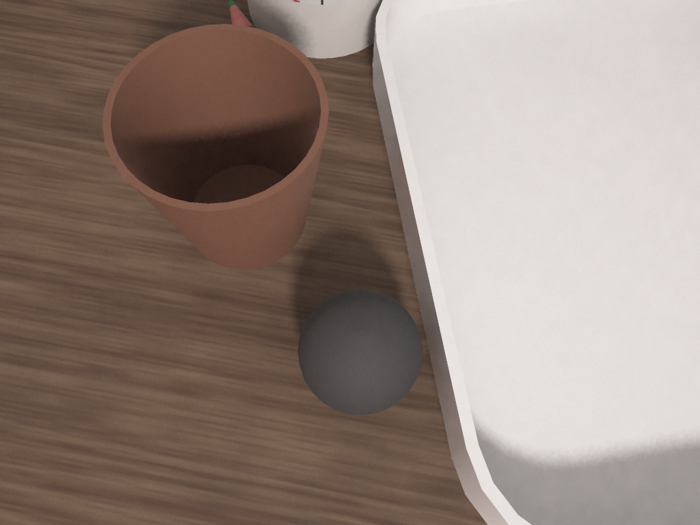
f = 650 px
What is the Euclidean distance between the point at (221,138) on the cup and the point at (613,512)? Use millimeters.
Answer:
Straight line: 242 mm.
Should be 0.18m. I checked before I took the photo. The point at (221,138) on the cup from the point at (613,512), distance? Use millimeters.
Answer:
Straight line: 180 mm.
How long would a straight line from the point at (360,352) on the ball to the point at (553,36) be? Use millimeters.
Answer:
I get 173 mm.
